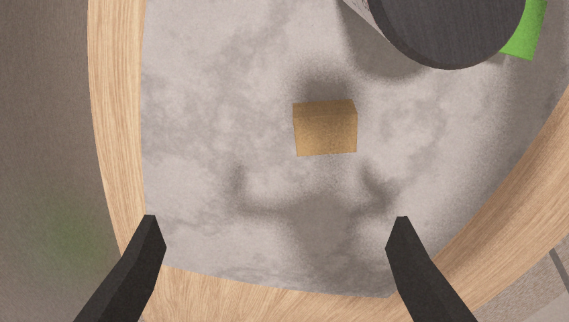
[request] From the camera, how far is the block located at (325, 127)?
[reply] 8.6 inches
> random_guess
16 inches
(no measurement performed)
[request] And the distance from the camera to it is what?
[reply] 8.6 inches
